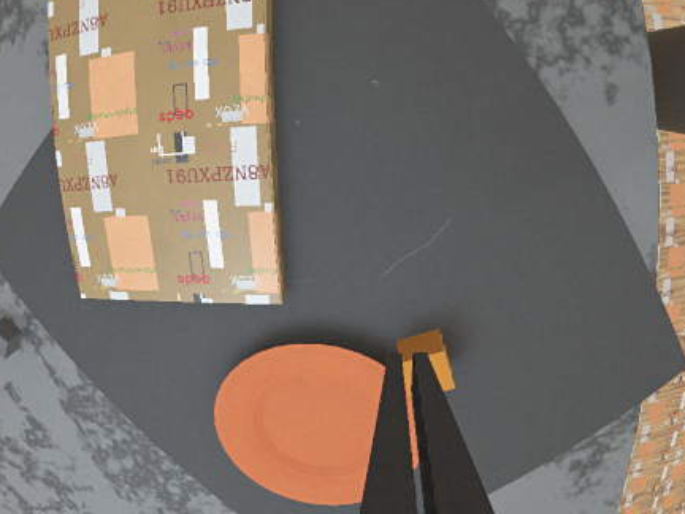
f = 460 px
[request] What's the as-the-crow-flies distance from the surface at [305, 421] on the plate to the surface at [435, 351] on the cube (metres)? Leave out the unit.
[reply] 0.108
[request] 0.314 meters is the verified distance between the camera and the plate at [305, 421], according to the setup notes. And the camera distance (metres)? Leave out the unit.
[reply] 0.314
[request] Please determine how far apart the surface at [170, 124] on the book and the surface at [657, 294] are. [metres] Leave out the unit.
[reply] 0.327
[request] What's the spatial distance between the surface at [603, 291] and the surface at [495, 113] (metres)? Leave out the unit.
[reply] 0.135
